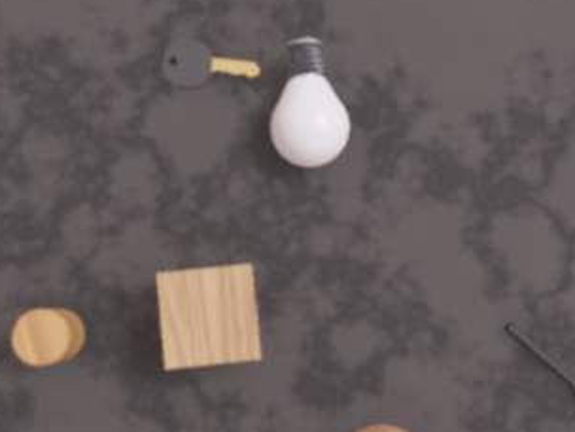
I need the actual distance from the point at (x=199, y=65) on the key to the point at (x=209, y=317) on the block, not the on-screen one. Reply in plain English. About 0.12 m apart.
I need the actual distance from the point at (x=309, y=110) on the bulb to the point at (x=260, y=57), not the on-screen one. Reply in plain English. Around 0.05 m.
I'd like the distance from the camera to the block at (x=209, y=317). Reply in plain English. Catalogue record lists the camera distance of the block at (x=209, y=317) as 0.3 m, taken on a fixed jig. Using the given value, 0.3 m.
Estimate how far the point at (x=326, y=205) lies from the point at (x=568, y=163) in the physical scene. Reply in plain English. 0.12 m
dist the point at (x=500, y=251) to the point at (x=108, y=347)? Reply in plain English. 0.18 m
